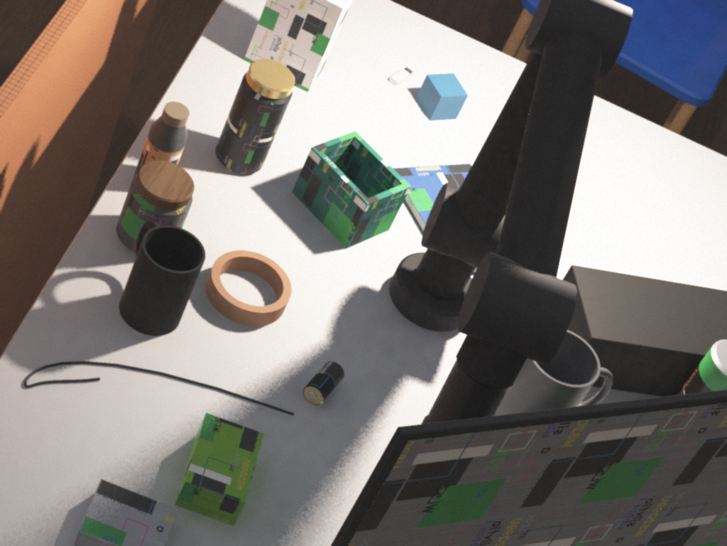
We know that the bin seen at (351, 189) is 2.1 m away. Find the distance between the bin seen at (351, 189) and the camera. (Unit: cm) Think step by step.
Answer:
Depth = 210.0 cm, as given
There's nothing to calculate: the depth is 210.0 cm.
